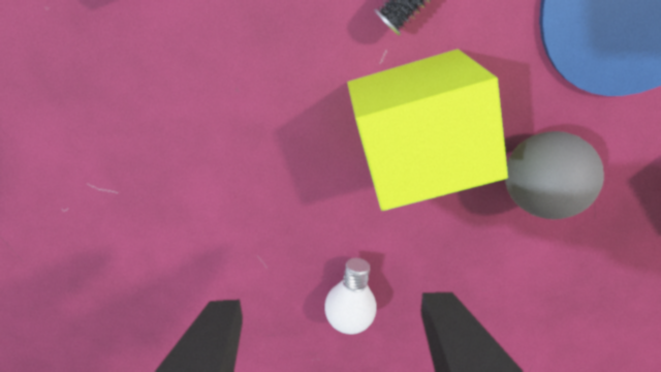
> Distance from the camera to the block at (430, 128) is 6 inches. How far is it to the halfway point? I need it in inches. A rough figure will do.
3 inches.
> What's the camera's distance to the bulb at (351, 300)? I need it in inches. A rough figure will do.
About 9 inches.
